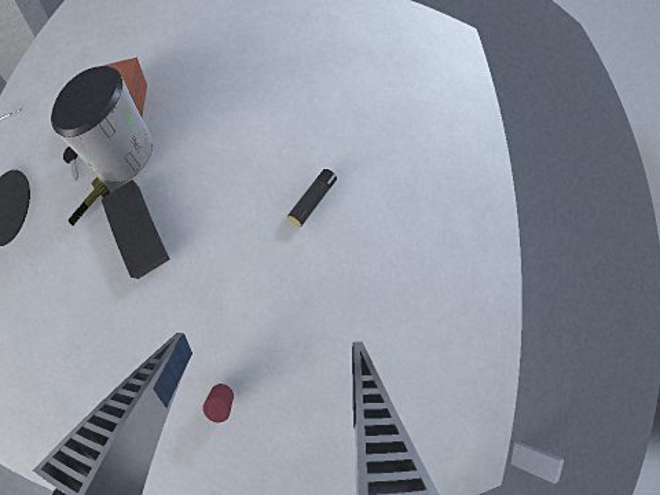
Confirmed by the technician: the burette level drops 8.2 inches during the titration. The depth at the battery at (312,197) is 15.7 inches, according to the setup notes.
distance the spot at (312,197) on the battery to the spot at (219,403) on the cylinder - 11 inches
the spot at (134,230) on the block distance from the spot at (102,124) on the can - 5.6 inches
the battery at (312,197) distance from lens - 15.7 inches
